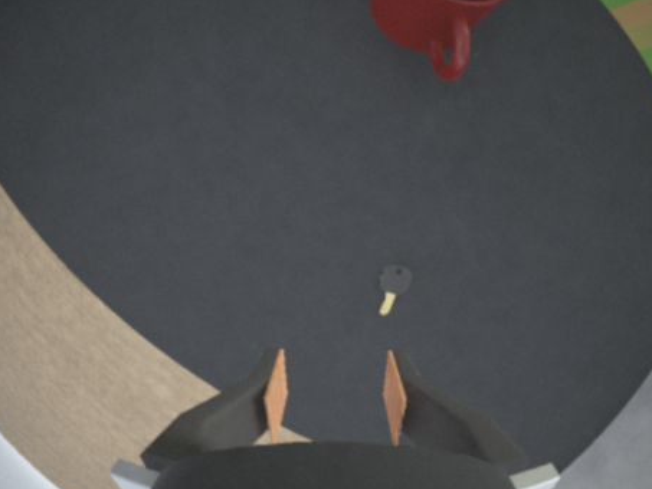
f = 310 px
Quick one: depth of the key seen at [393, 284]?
23 cm
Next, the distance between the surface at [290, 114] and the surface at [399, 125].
8 cm
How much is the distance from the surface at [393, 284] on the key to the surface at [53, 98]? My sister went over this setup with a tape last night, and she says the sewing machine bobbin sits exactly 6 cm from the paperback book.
38 cm
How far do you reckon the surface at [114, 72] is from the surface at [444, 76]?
27 cm
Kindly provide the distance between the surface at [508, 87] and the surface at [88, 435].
261 cm
